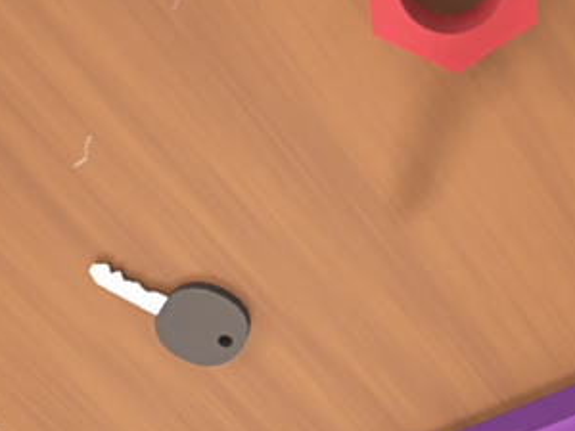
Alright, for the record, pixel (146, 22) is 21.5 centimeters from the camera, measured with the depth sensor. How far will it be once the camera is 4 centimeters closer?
17.5 centimeters
